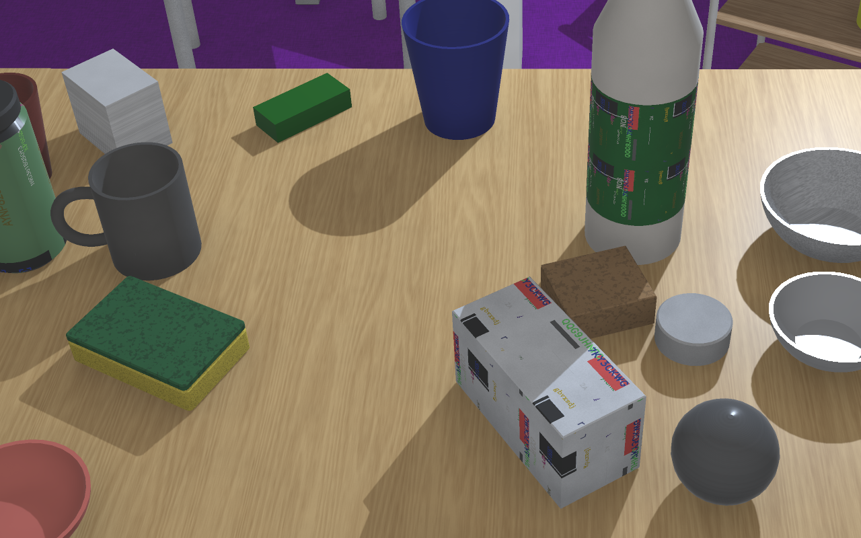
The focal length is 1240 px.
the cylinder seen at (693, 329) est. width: 2.1 inches.
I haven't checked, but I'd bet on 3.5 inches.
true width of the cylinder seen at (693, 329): 2.1 inches.
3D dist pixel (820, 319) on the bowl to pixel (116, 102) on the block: 23.4 inches.
